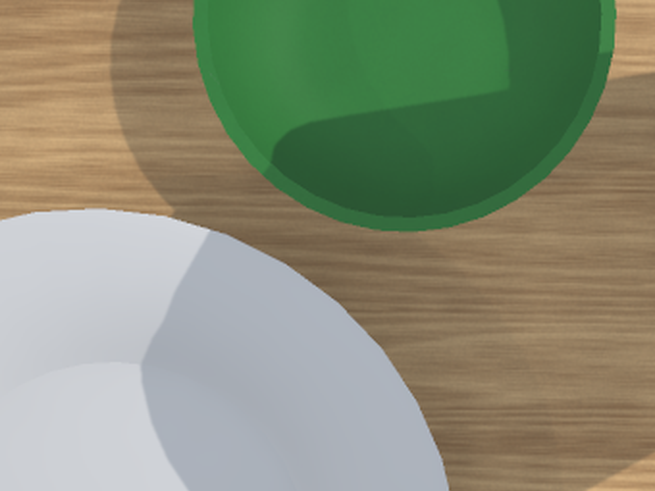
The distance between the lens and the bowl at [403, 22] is 20 cm.
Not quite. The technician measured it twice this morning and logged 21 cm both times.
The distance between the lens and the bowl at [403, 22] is 21 cm.
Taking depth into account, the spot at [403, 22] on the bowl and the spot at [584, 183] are 6 cm apart.
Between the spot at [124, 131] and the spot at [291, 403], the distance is 8 cm.
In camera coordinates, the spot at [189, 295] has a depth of 21 cm.
